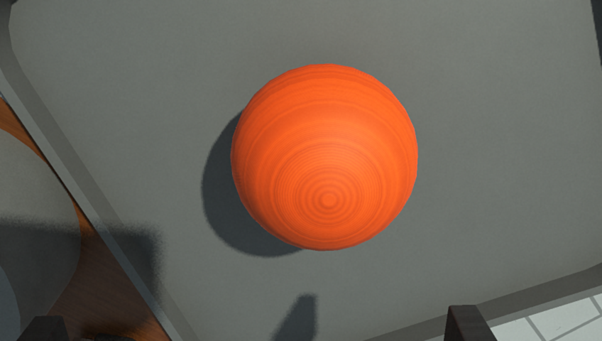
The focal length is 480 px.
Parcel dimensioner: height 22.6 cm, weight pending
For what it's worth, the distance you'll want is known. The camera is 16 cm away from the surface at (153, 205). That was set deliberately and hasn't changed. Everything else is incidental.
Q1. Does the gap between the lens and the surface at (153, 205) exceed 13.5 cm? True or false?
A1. True.

